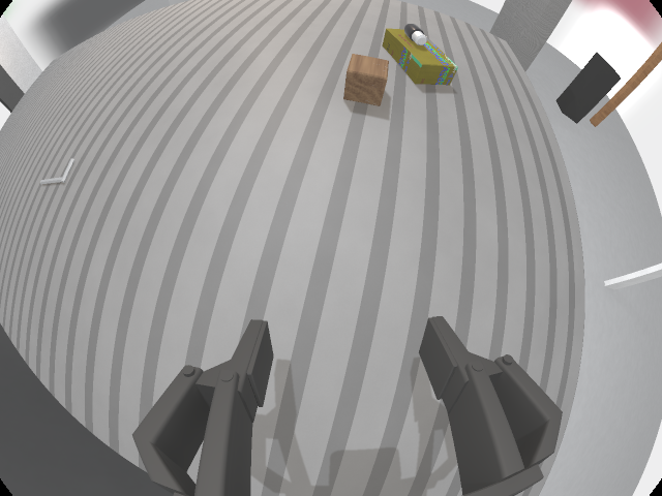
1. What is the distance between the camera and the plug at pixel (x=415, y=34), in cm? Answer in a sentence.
The plug at pixel (x=415, y=34) sits 18.2 cm from the camera.
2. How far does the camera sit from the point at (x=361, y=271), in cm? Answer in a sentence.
Measured from the camera, the point at (x=361, y=271) is 15.1 cm away.
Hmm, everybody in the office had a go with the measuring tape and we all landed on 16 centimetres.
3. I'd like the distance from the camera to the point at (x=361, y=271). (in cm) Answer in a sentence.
The point at (x=361, y=271) sits 16 cm from the camera.
